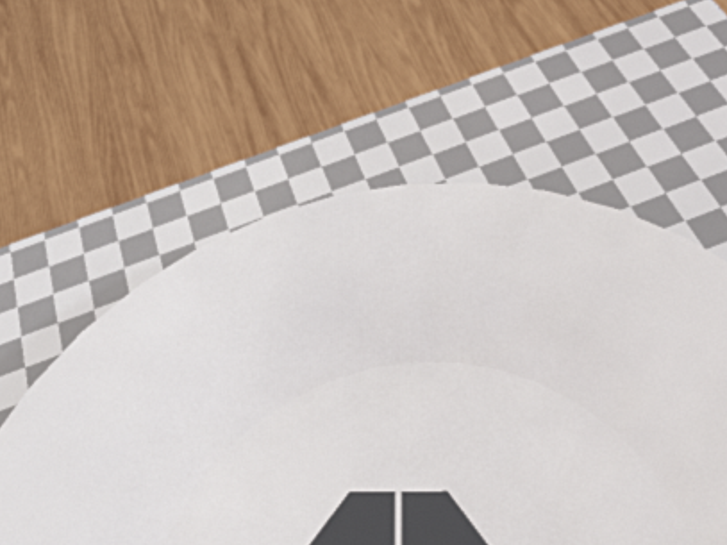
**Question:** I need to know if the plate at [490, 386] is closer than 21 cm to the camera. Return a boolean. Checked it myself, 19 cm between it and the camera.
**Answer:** True

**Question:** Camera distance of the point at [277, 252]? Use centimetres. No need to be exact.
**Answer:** About 21 cm.

